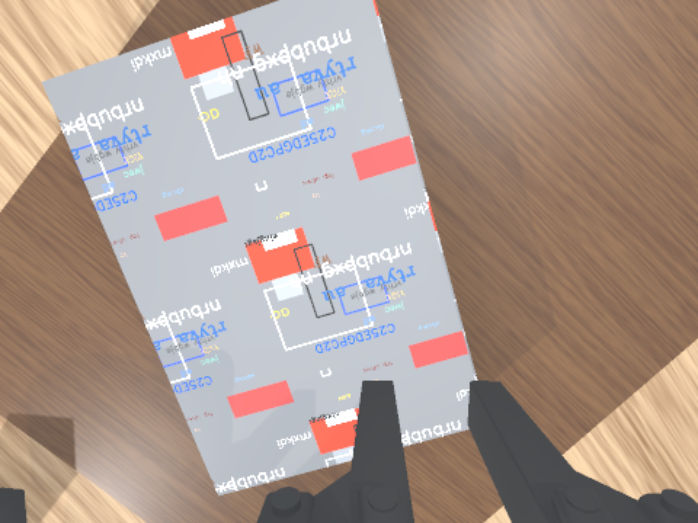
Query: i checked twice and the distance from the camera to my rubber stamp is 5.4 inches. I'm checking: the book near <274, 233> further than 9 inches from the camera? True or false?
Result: False
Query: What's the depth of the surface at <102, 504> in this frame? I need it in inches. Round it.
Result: 9 inches
